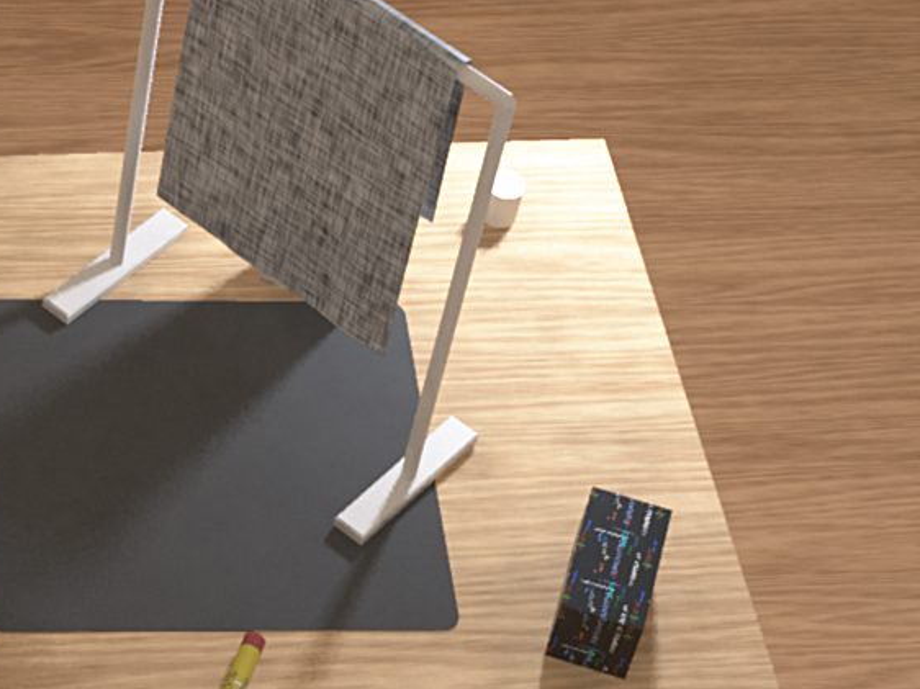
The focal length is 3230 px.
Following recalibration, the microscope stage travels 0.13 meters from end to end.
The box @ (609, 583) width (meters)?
roughly 0.07 meters
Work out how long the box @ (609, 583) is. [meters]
roughly 0.14 meters
